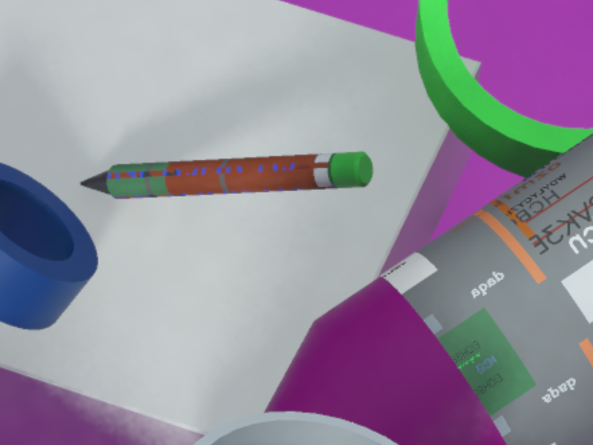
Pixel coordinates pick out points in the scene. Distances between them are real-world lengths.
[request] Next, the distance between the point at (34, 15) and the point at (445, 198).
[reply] approx. 0.4ft
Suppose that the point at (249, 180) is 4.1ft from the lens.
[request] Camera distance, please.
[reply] 4.1ft
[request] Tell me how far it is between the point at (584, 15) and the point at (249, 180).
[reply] approx. 0.6ft
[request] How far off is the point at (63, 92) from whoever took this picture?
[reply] approx. 4.3ft
